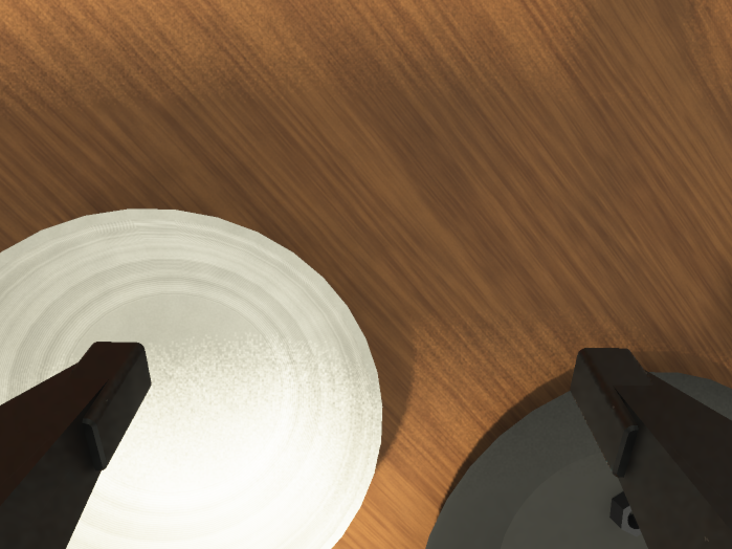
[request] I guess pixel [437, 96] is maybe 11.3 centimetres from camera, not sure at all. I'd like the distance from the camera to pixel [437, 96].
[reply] 20.5 centimetres.
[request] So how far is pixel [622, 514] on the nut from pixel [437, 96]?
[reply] 19.1 centimetres.
